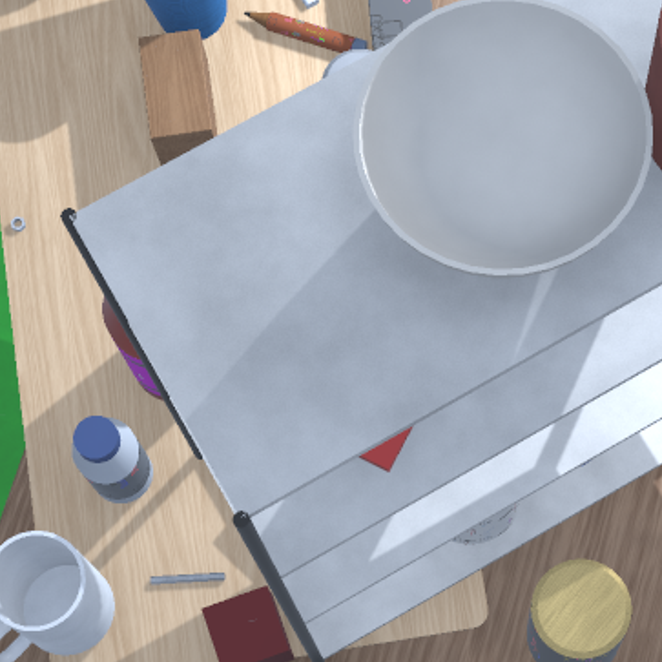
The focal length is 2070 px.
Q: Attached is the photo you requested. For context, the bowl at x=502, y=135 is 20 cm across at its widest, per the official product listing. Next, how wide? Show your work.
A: Real size = 20.0 cm (as stated)
There's nothing to calculate: the width is 20.0 cm.
